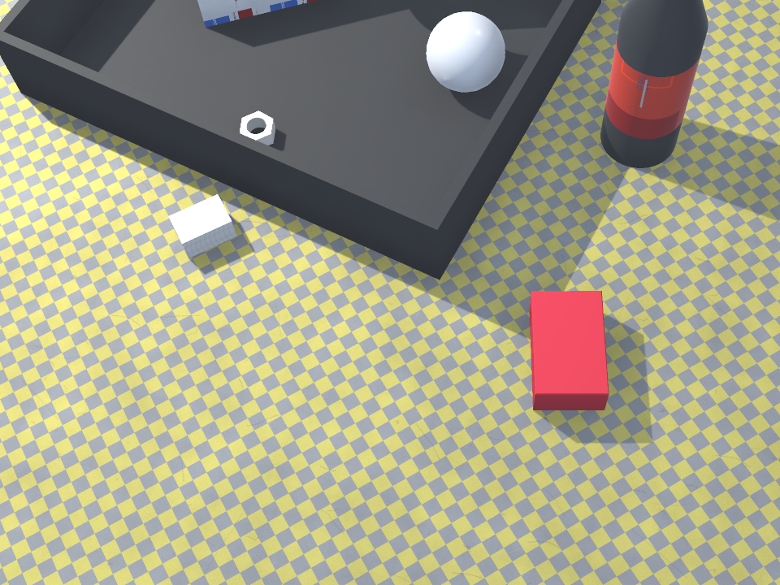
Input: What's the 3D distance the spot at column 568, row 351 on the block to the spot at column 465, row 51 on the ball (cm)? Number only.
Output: 25.4
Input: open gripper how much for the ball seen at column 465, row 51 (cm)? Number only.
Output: 6.2
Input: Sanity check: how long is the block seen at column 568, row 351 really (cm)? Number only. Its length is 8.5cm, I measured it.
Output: 8.5
